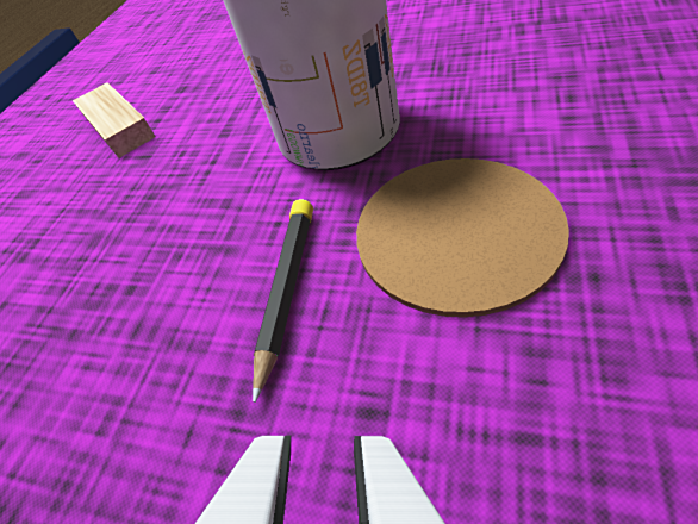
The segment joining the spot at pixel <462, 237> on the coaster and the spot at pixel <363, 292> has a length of 2 inches.
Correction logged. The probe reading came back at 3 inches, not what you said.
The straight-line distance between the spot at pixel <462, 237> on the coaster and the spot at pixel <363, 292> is 3 inches.
